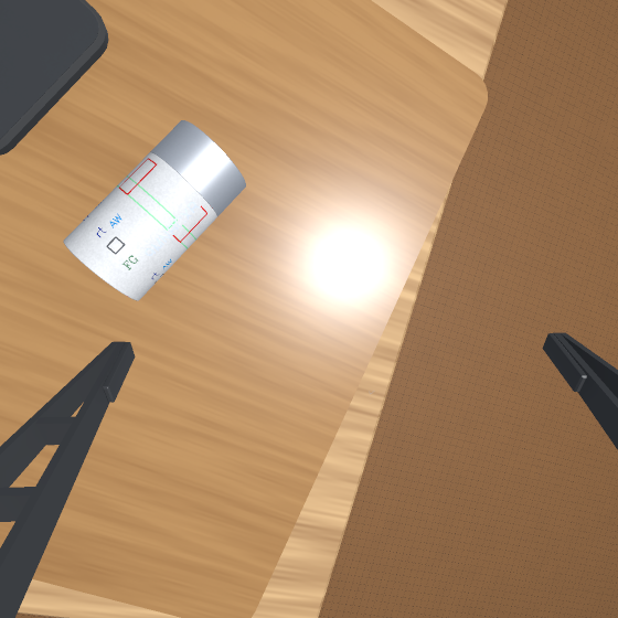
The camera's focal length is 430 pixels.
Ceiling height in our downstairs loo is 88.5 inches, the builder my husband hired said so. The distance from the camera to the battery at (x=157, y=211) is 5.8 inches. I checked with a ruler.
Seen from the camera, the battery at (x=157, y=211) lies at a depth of 5.8 inches.
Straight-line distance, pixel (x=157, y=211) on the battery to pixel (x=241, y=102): 2.7 inches.
